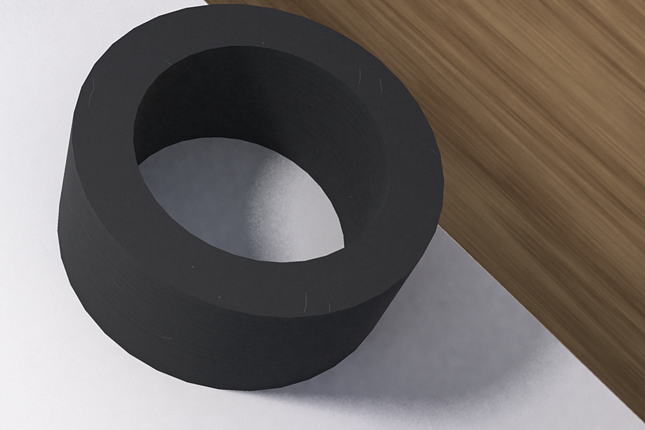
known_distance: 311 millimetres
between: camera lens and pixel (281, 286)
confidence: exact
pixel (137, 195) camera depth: 314 millimetres
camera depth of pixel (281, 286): 311 millimetres
